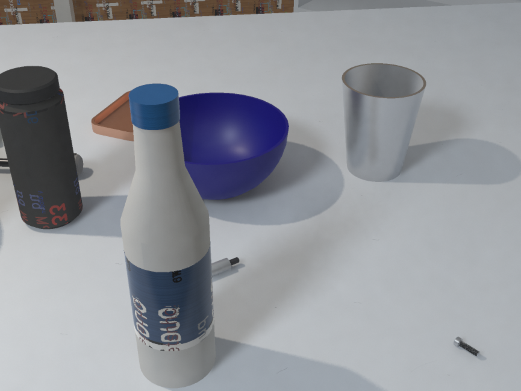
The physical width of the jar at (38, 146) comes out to 59 mm.
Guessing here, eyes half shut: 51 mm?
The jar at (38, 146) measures 59 mm across.
